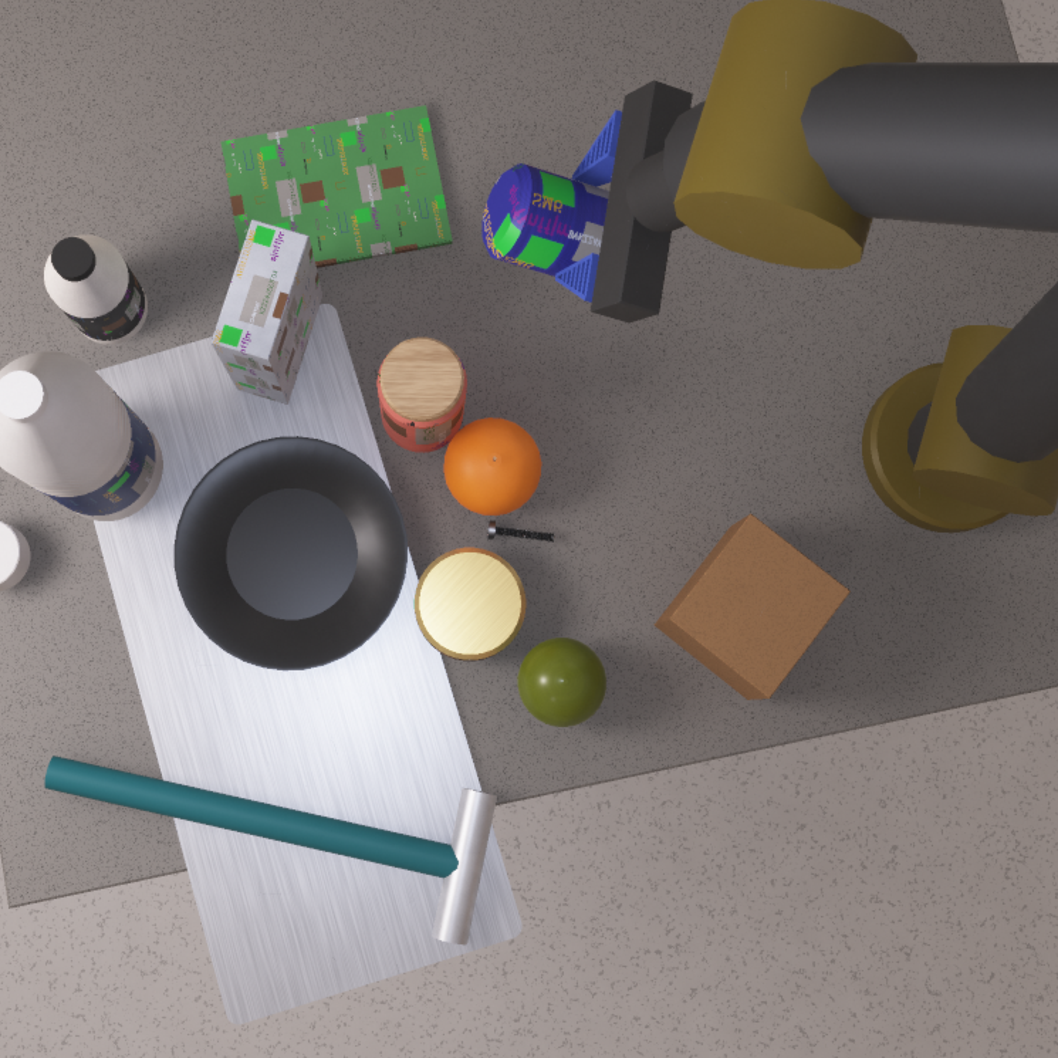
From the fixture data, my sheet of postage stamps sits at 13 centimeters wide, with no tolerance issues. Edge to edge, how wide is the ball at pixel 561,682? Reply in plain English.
The physical width of the ball at pixel 561,682 comes out to 6 centimeters.
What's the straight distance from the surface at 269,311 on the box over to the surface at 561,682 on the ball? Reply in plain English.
Measured point to point, the surface at 269,311 on the box and the surface at 561,682 on the ball are 35 centimeters apart.
